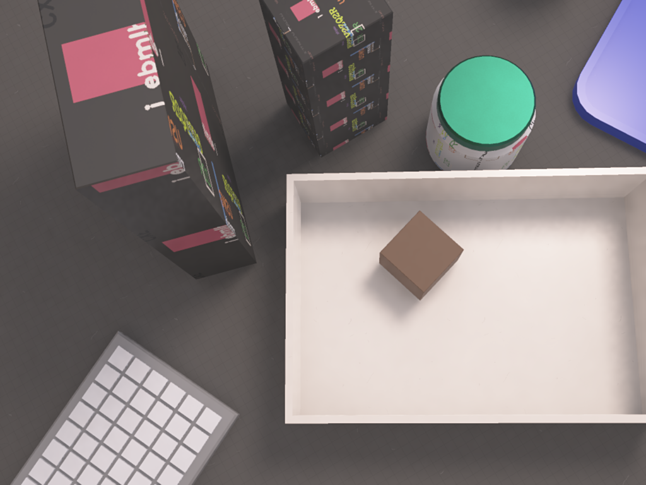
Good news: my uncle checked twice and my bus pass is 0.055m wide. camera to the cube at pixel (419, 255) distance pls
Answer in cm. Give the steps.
Actual size ≈ 5.0 cm
Edge pixels: (397, 234), (442, 275)
Size in the image = √((442 - 397)² + (275 - 234)²) = 61 px
Focal length ≈ 790 px
Depth = focal length · actual size / size in the image = 790 · 5.0 / 61 = 64.8 cm
